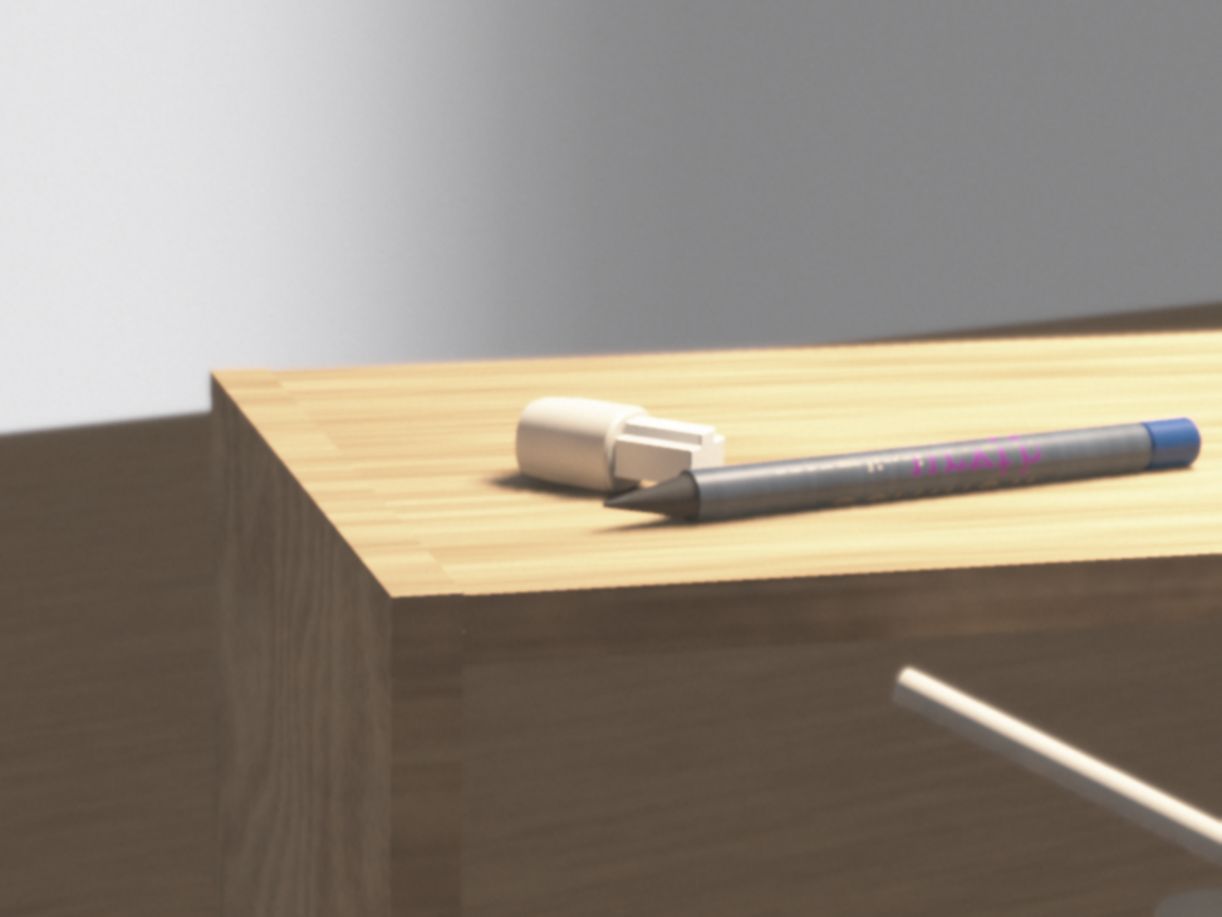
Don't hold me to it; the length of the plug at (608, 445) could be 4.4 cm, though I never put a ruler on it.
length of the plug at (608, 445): 3.6 cm
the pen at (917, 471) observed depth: 60.2 cm
